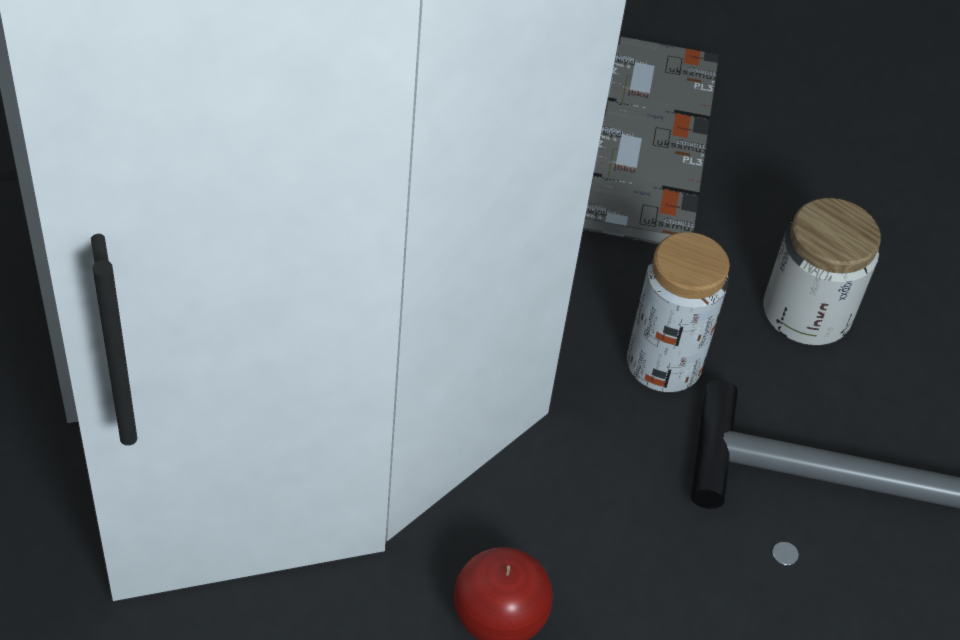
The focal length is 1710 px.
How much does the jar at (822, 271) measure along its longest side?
13 centimeters.
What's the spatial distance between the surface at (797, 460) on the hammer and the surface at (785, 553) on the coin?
8 centimeters.
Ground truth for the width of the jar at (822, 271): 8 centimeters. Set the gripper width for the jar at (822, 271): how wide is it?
8 centimeters.
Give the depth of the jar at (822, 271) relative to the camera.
146 centimeters.
